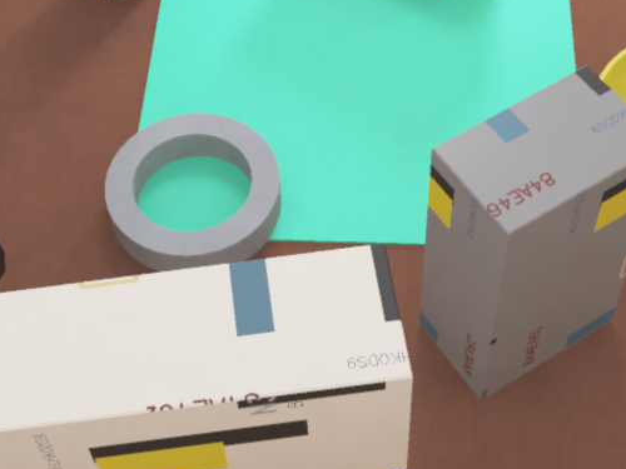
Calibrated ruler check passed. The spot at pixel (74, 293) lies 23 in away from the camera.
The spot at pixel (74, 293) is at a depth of 23 in.
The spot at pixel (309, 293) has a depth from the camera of 22.8 in.
